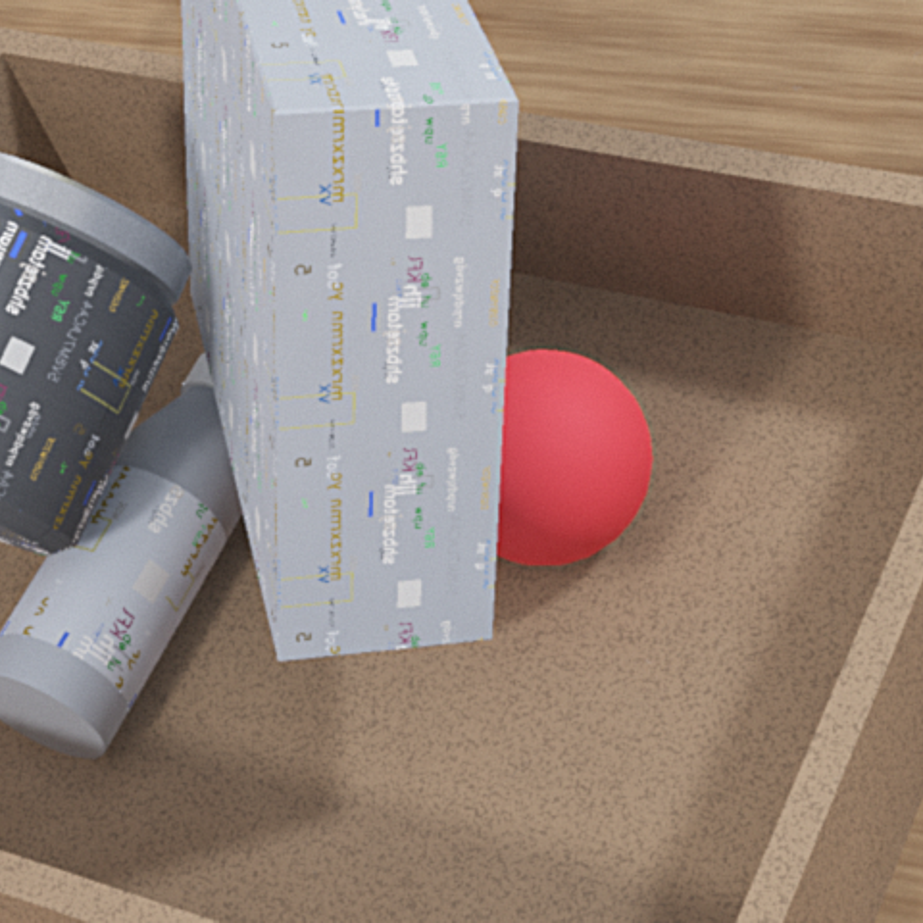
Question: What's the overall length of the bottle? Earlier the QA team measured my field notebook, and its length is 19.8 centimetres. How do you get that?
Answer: Distance from the camera ≈ 81.2 cm
Edges: (25, 736), (220, 415)
Size in the image = √((220 − 25)² + (736 − 415)²) = 376 px
Focal length ≈ 2550 px
Actual size = distance from the camera × size in the image / focal length = 81.2 × 376 / 2550 = 12.0 cm
